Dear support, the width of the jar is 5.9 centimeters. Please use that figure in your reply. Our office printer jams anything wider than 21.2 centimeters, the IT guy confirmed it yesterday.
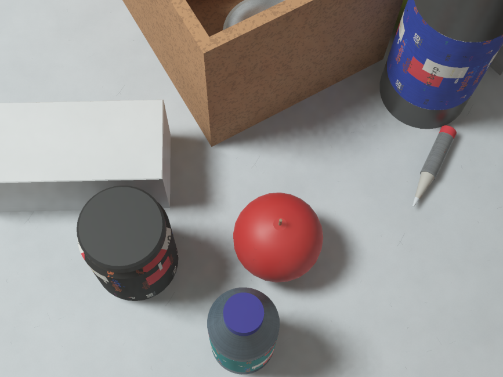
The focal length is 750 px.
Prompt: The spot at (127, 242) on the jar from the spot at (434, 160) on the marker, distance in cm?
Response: 24.1 centimeters

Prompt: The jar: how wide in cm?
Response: 5.9 centimeters, as you mentioned.

